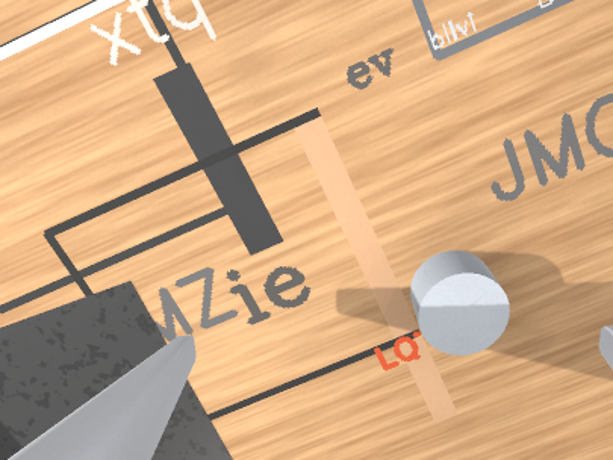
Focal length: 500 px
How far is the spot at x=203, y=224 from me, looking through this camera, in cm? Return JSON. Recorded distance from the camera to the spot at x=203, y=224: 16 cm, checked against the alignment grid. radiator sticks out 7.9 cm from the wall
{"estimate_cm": 16}

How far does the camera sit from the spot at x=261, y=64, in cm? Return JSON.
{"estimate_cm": 14.3}

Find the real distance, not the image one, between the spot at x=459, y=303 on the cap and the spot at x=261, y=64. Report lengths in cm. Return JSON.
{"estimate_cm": 9}

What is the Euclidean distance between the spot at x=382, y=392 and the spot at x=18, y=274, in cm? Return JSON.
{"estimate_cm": 12.5}

